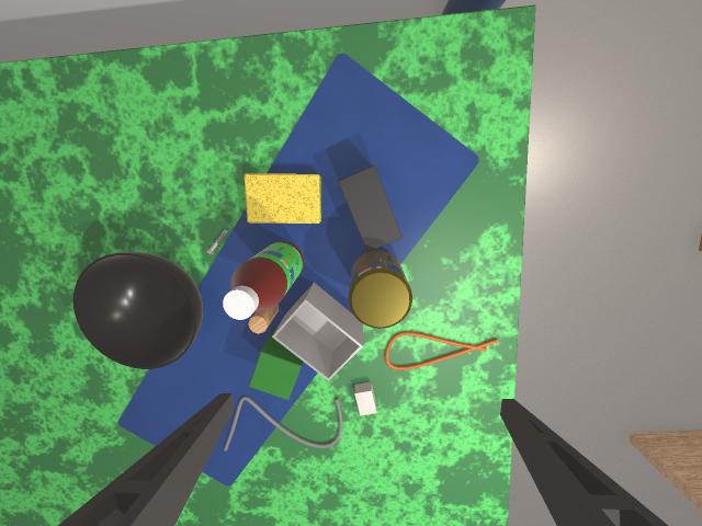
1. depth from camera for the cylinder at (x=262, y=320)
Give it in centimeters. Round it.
43
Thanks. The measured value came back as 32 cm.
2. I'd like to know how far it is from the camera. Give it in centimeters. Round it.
32
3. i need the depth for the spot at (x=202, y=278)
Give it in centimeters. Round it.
36
